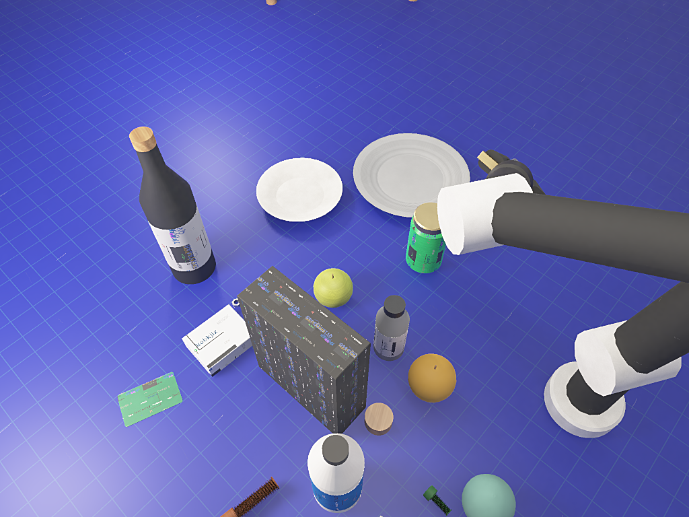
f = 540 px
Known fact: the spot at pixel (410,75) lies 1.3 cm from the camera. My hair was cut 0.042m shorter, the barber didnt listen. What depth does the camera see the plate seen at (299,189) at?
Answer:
1.05m
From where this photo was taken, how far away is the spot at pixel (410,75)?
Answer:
About 1.265m, going by the photo. Is 1.3 cm a typo?
